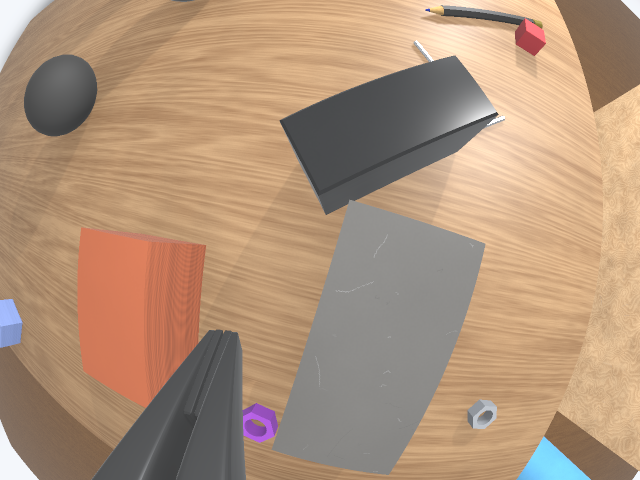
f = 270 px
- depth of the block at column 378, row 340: 8 cm
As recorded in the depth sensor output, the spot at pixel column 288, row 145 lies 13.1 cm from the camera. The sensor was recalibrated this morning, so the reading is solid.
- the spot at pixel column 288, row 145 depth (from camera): 13.1 cm
